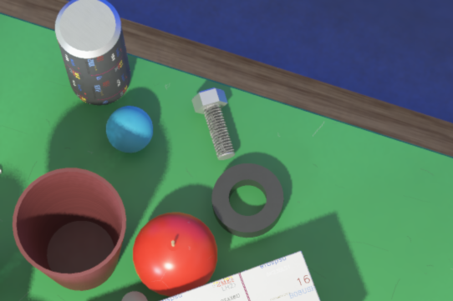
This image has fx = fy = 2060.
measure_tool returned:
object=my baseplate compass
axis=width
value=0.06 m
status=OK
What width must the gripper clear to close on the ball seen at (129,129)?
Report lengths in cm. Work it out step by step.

Distance from the camera ~ 173.9 cm
Edge pixels: (106, 129), (152, 129)
Span in the image = 152 - 106 = 46 px
Physical span = distance from the camera * span in the image / focal length = 173.9 * 46 / 2060 = 3.9 cm
